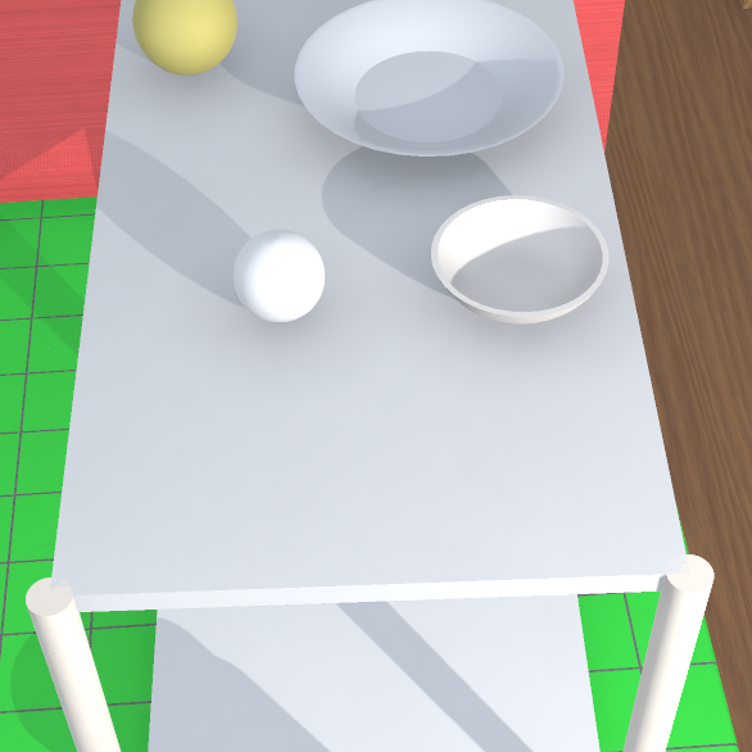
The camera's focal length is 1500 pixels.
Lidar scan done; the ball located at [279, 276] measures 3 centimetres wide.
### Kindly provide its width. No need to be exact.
It's 3 centimetres.

